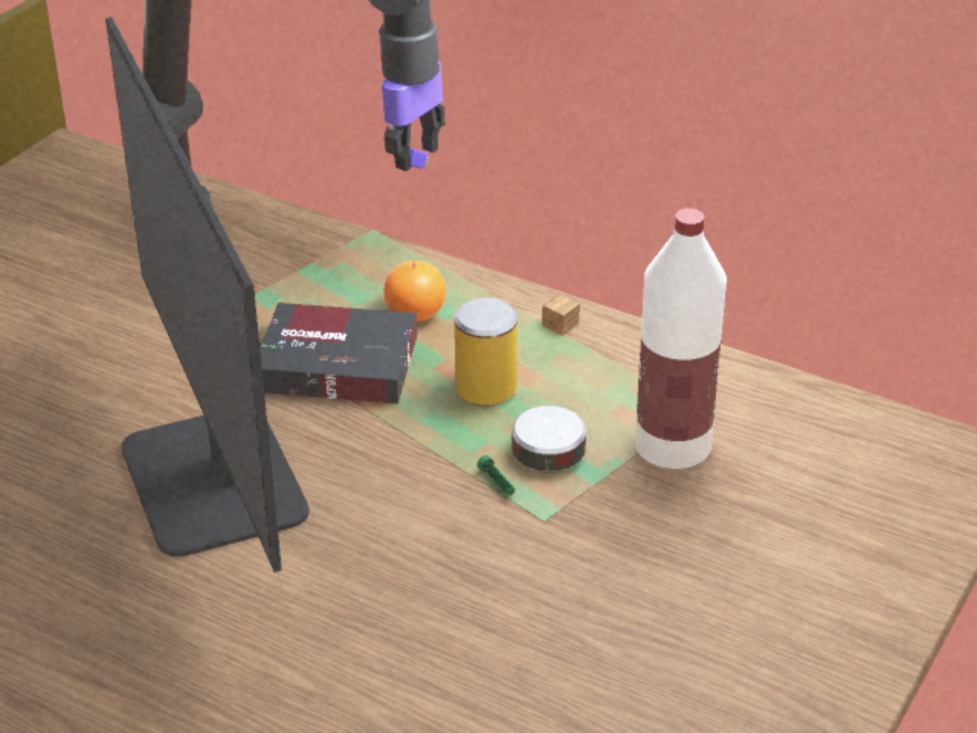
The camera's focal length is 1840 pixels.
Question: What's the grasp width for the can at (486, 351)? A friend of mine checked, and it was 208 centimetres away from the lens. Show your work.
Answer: Depth = 208.0 cm (given)
Opposite edges: (455, 351), (516, 351)
Size in the image = 516 - 455 = 61 px
Actual size = depth × size in the image / focal length = 208.0 × 61 / 1840 = 6.9 cm
